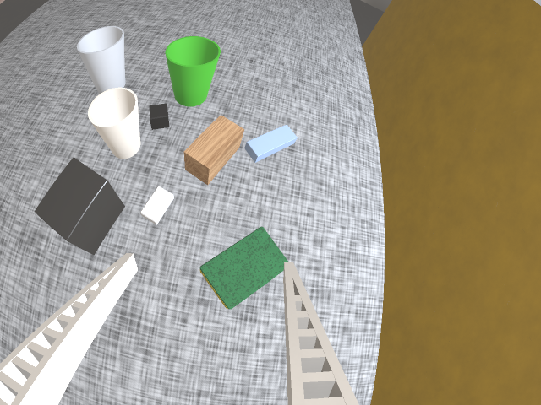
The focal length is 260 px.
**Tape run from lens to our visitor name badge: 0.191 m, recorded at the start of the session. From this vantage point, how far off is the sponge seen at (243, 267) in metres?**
about 0.303 m

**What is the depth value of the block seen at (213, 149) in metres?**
about 0.336 m

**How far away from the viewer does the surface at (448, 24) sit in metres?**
about 0.51 m

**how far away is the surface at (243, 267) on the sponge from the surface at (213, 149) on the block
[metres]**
about 0.16 m

